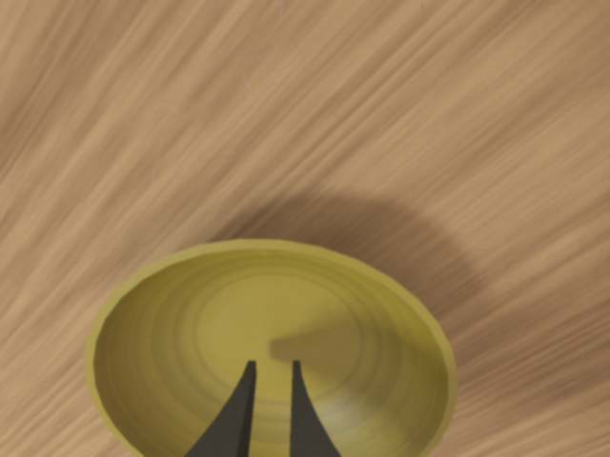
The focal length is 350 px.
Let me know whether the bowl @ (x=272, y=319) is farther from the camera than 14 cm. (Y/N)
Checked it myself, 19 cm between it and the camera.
Y
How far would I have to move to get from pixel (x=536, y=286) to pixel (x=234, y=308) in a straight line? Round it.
16 cm
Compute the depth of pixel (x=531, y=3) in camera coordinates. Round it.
13 cm
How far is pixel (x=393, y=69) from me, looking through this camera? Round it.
14 cm
